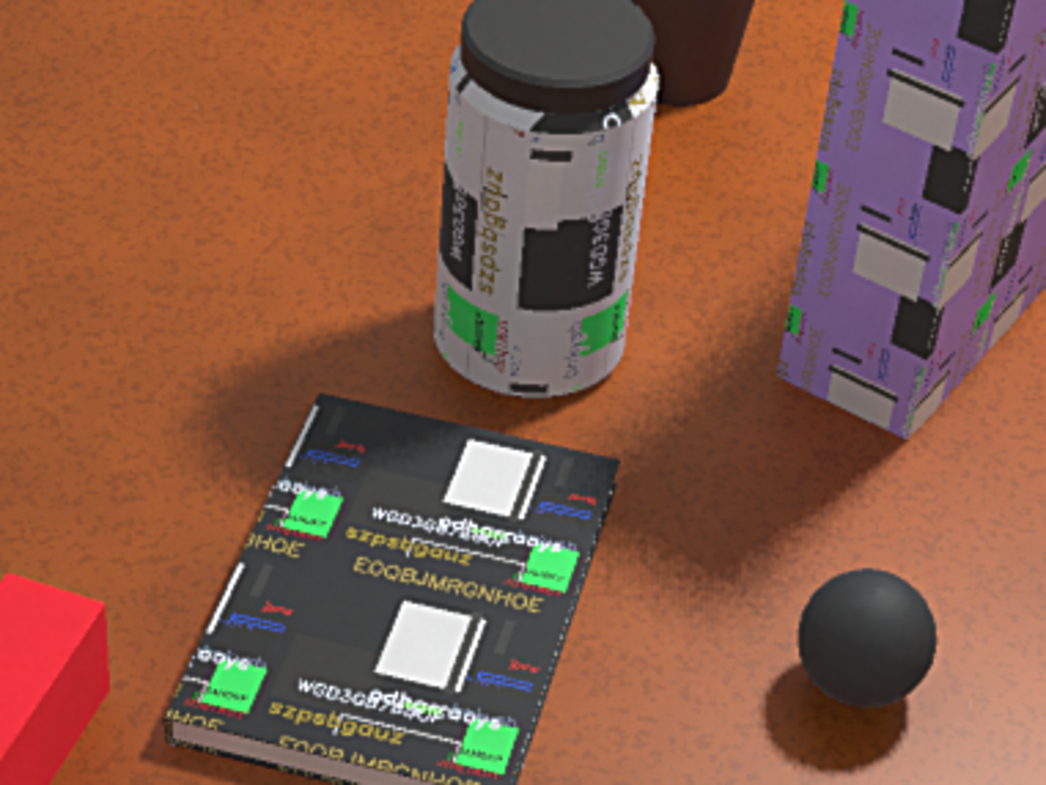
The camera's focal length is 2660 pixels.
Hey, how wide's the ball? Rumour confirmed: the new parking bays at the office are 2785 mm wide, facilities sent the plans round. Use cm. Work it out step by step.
Distance ~ 91.4 cm
Edges: (797, 638), (934, 638)
Apparent size = 934 - 797 = 137 px
Real size = distance * apparent size / focal length = 91.4 * 137 / 2660 = 4.7 cm
